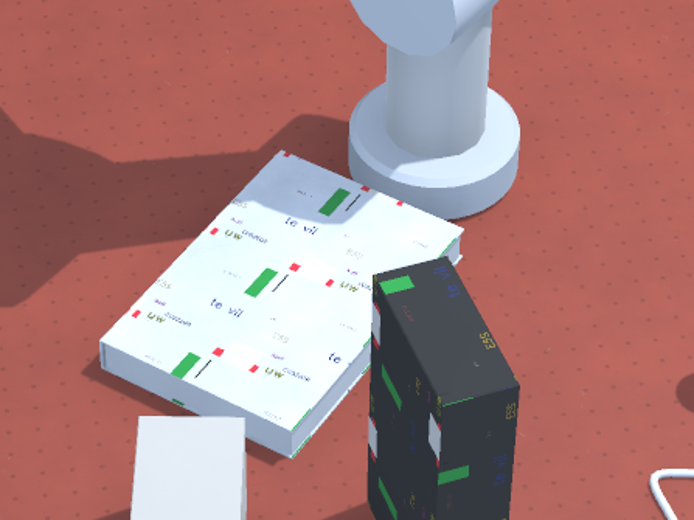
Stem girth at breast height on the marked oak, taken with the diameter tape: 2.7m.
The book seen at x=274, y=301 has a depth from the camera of 1.6m.
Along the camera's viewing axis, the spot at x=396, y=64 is 1.6m out.
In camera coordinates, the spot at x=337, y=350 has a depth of 1.6m.
